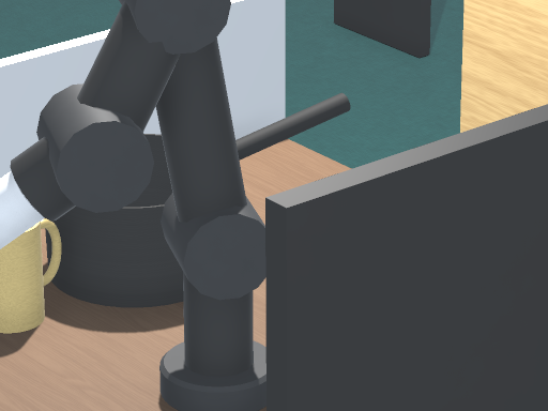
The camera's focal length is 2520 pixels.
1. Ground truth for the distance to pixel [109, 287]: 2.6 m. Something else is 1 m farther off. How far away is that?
3.6 m
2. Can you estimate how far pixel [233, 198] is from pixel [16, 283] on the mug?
~0.31 m
